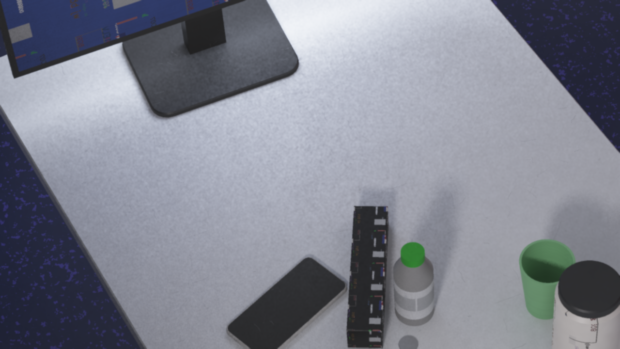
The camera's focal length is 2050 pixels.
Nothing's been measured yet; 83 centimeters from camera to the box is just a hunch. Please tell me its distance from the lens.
approximately 261 centimeters
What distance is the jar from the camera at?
approximately 244 centimeters
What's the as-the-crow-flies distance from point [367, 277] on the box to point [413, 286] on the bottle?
approximately 9 centimeters
